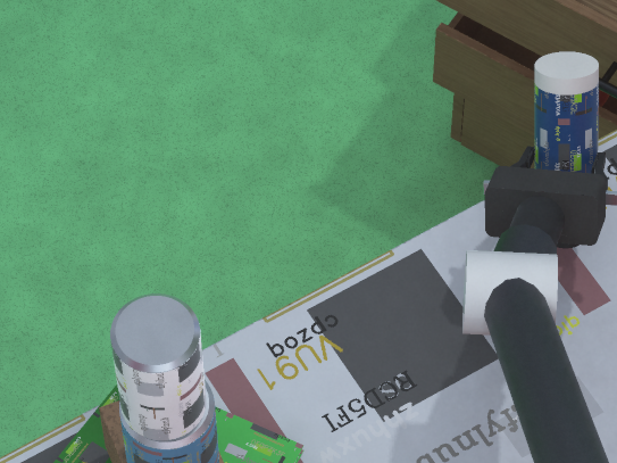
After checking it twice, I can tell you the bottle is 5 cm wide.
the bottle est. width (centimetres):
5
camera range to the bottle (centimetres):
212
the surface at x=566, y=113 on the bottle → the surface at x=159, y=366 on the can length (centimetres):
47
